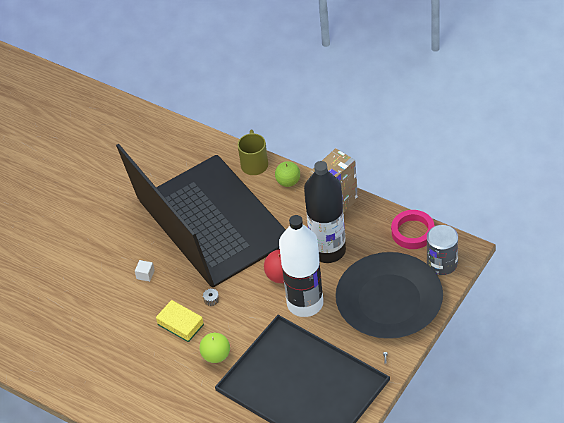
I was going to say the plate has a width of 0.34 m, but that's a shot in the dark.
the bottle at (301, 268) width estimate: 0.09 m
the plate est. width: 0.25 m
